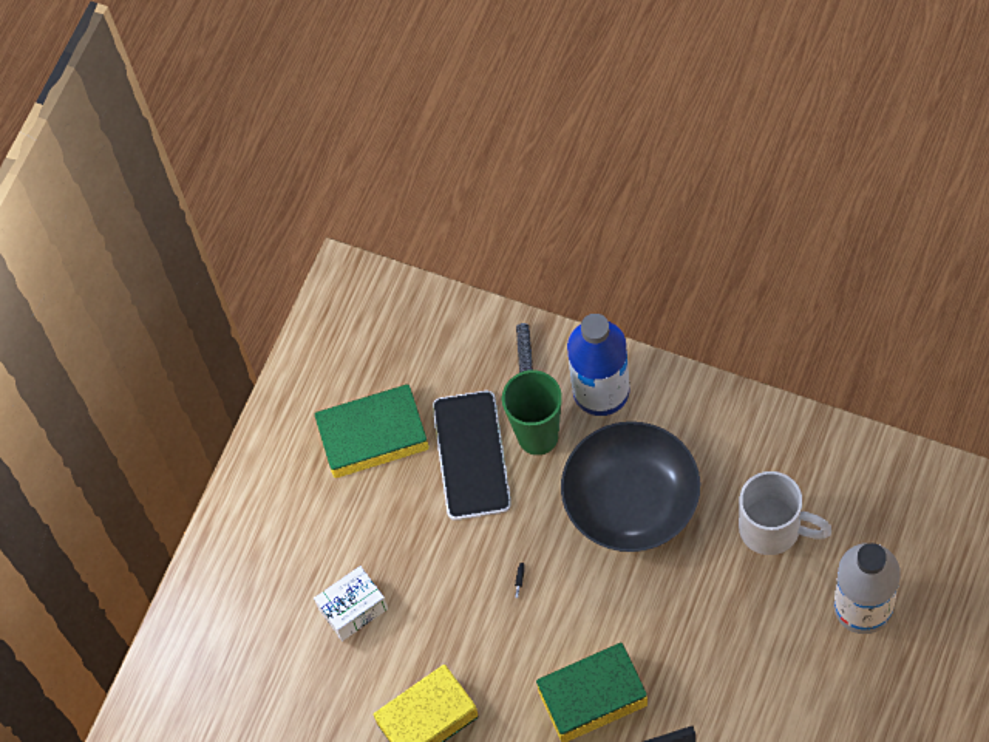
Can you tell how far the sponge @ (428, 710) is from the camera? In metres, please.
2.73m
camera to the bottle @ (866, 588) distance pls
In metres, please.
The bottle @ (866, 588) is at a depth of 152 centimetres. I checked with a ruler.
1.52m
